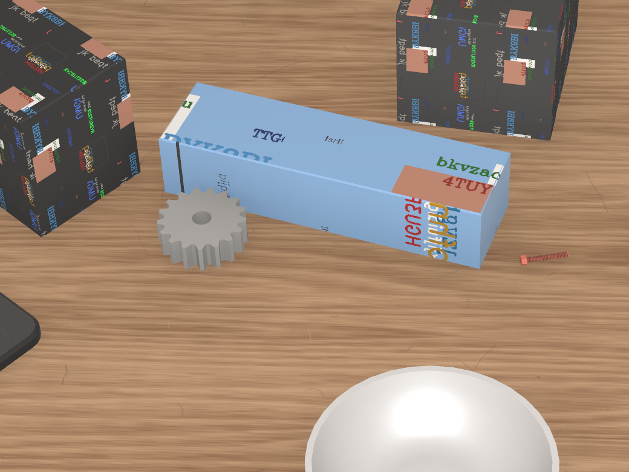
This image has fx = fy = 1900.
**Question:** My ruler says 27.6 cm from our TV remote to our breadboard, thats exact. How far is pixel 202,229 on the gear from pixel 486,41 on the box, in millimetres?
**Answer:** 177

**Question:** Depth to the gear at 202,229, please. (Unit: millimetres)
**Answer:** 965

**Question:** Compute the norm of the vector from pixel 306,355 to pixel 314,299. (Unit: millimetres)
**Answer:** 37

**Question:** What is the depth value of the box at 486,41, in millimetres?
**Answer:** 988

